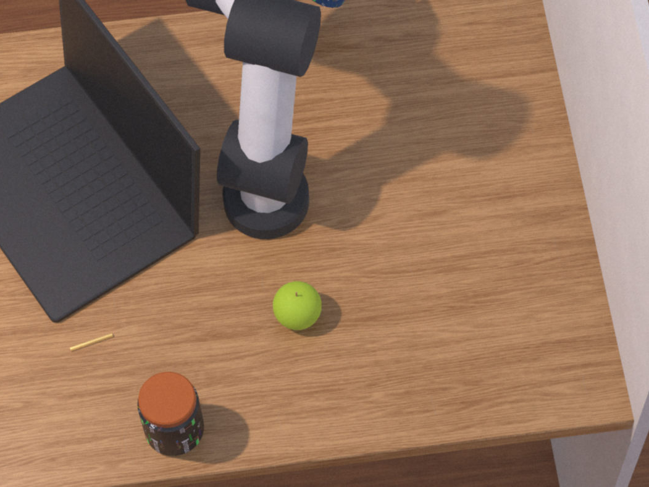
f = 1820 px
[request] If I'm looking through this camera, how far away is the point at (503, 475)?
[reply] 3.2m.
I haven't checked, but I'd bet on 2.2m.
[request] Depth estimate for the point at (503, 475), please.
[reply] 3.2m.
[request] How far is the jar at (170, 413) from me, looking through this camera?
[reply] 2.36m.
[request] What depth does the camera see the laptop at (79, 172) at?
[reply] 2.64m.
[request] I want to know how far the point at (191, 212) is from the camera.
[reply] 2.55m.
